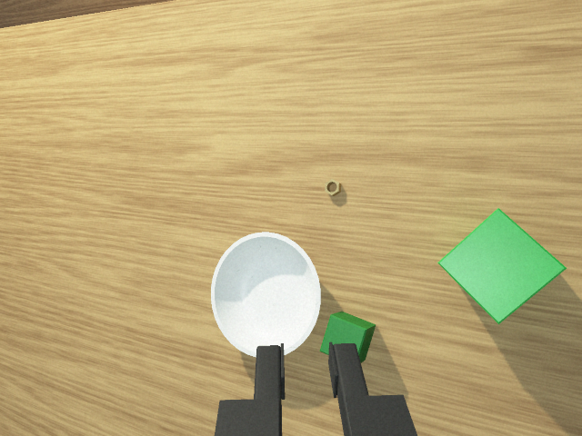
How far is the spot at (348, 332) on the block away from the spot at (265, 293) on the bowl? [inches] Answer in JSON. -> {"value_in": 2.8}
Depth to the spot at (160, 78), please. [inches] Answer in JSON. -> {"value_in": 14.3}
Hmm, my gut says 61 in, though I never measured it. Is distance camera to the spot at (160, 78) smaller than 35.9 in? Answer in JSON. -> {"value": true}
